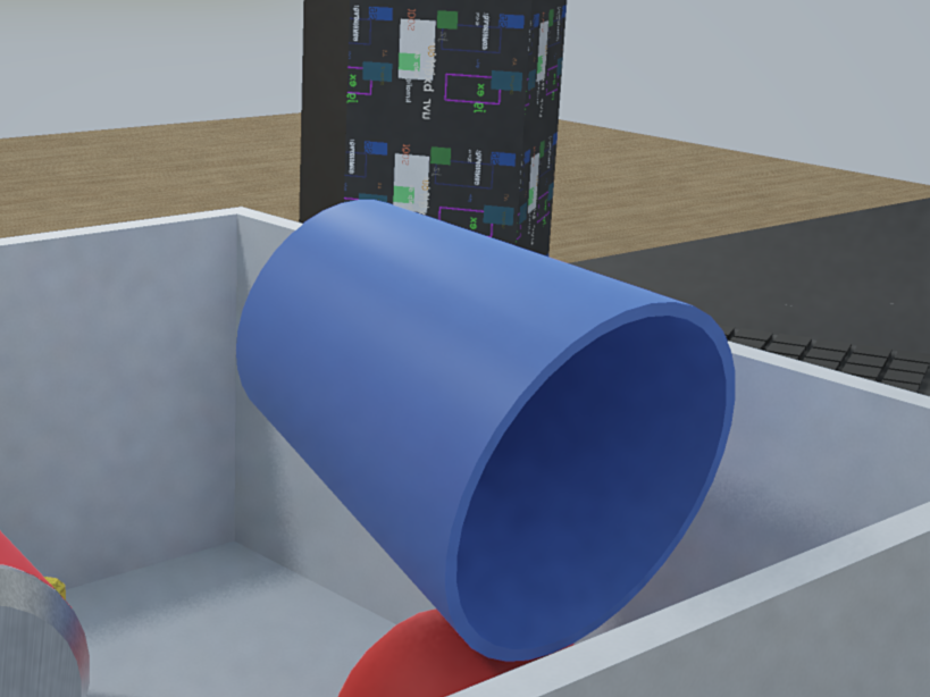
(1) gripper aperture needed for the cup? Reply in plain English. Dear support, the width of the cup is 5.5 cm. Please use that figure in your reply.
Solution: The stated value is 5.5 cm.
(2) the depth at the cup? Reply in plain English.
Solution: The camera is 24.1 cm from the cup.
